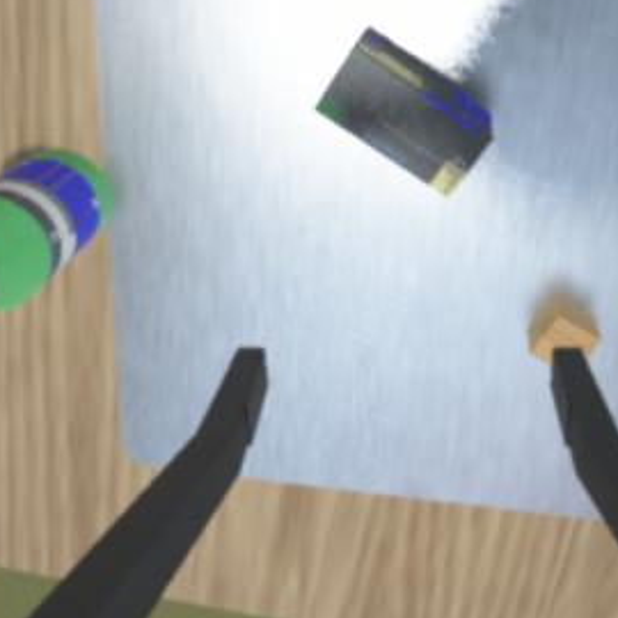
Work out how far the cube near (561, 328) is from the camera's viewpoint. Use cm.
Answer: 38.6 cm.
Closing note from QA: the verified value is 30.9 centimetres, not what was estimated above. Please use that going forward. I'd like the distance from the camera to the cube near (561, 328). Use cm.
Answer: 30.9 cm.
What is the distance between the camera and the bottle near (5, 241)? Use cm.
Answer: 27.4 cm.
